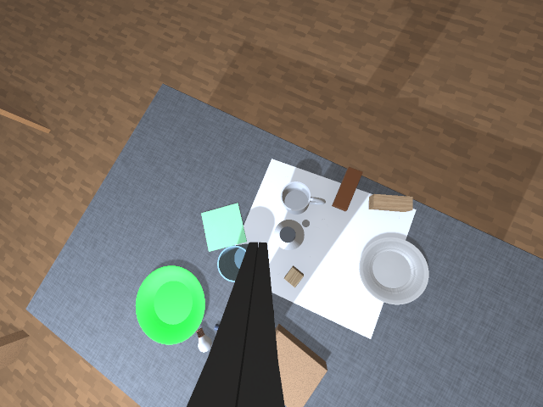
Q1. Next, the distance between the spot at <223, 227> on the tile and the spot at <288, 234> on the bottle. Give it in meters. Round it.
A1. approx. 0.24m

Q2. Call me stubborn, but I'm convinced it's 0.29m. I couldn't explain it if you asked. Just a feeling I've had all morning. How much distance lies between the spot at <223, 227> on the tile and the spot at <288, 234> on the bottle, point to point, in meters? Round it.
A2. approx. 0.24m

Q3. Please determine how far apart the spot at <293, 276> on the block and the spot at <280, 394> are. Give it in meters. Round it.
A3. approx. 0.47m

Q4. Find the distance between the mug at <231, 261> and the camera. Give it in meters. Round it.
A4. approx. 0.54m

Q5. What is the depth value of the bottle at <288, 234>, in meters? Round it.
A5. approx. 0.41m

